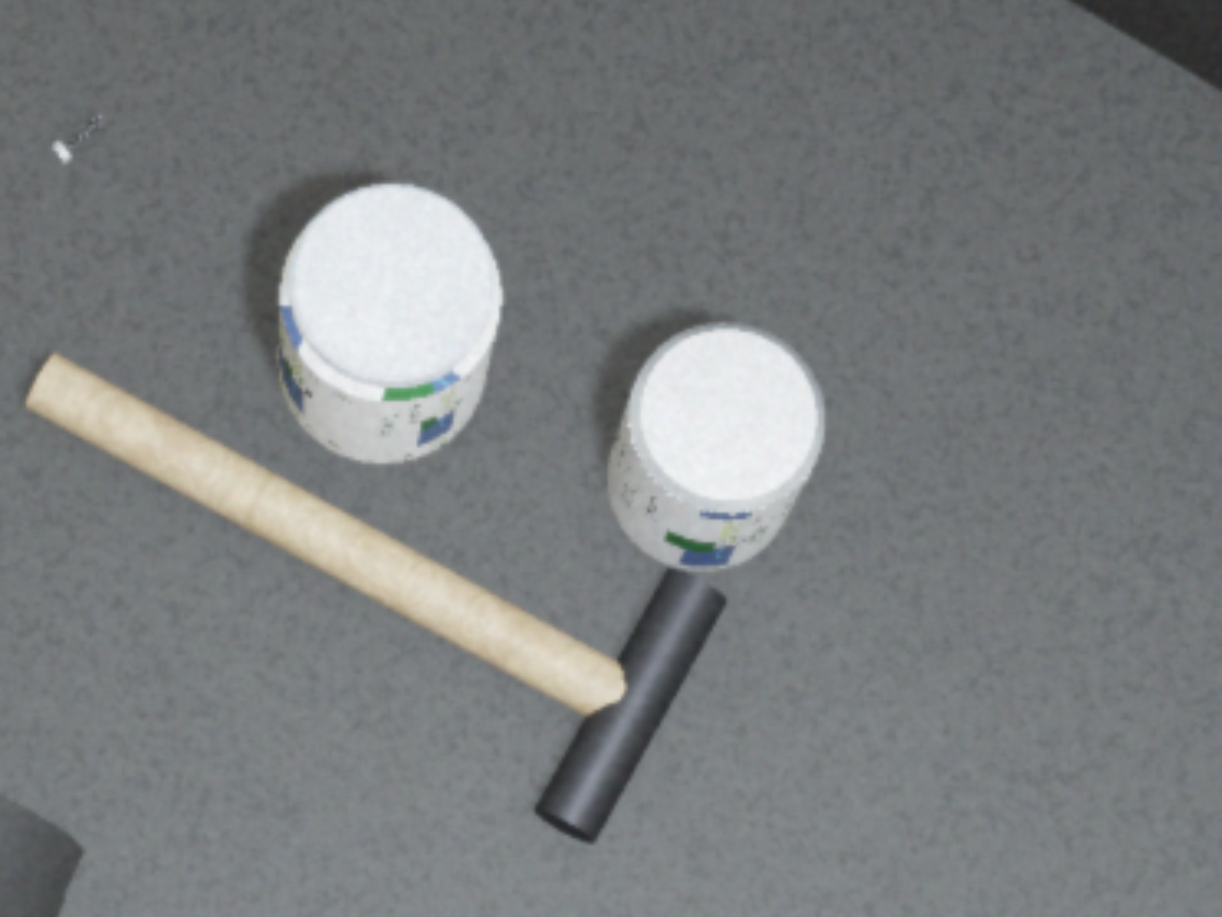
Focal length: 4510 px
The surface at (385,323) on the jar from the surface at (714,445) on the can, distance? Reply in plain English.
It's about 0.13m.
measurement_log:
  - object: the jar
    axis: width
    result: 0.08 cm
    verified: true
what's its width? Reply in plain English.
I think there's been a mix-up: it looks like 0.08m, not 0.08 cm.
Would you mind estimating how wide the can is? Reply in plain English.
I'd estimate 0.07m.
